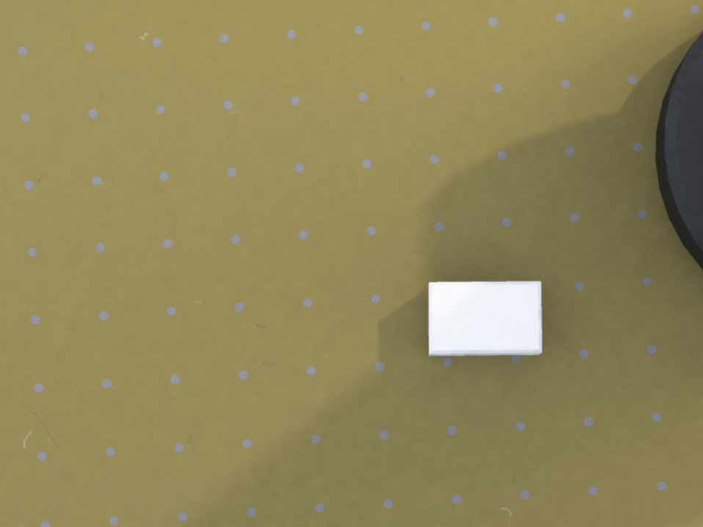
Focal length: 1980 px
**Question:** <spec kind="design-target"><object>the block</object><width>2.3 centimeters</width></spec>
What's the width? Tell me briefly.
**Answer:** The width across the block works out to 2.7 centimeters.

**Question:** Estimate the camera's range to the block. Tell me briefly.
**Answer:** The camera sees the block at a depth of 72.6 centimeters.

